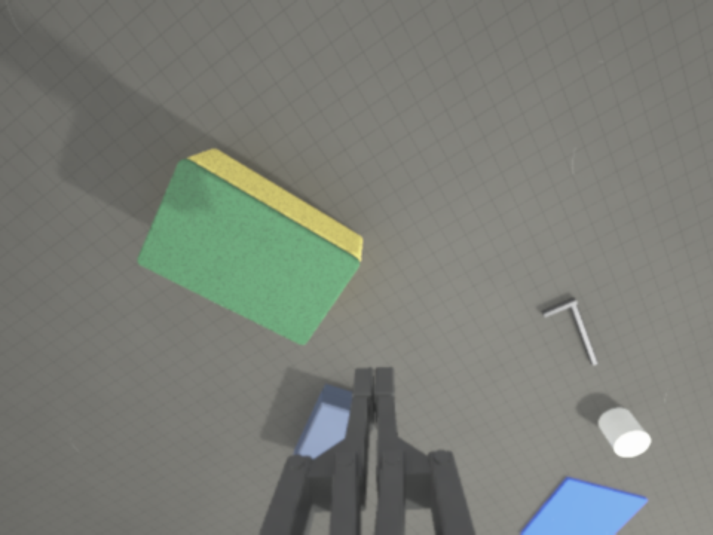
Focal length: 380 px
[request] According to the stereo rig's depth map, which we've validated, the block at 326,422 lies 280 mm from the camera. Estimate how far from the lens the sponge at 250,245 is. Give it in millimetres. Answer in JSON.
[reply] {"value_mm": 205}
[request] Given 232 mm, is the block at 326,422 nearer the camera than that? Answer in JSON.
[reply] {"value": false}
